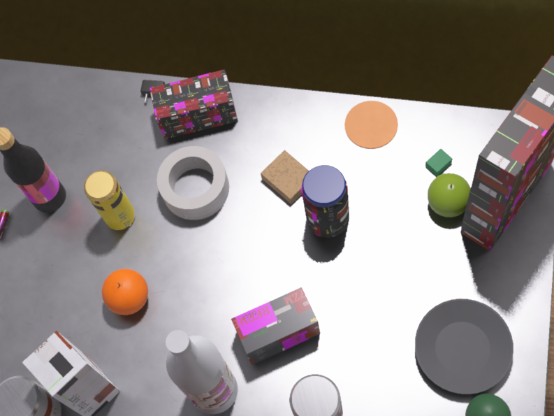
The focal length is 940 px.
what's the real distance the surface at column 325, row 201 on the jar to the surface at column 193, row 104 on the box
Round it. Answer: About 1 foot.
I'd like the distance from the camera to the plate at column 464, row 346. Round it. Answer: About 5 feet.
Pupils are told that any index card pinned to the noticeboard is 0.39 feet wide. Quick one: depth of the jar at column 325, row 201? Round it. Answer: About 5 feet.
